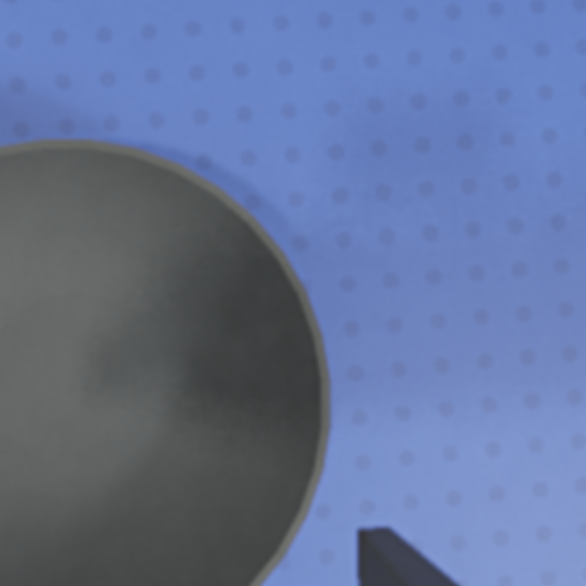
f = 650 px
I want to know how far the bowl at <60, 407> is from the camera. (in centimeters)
23.4
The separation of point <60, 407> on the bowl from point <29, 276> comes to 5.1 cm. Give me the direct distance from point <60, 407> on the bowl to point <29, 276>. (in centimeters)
5.1
